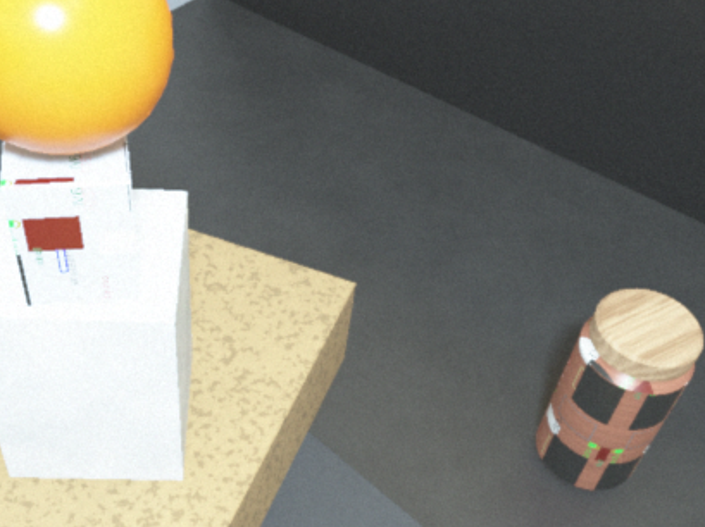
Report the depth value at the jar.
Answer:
about 18.5 inches
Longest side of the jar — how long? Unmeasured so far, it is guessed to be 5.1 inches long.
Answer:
about 4.8 inches
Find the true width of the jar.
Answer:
about 2.3 inches
